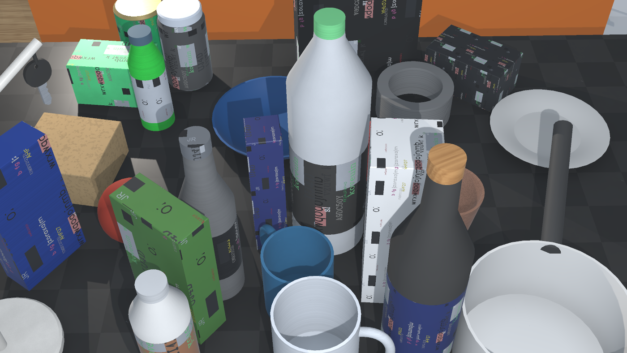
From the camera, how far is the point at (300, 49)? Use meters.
1.09
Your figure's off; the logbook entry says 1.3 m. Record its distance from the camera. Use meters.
1.3
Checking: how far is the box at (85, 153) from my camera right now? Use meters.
1.12
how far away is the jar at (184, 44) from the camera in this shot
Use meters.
1.24
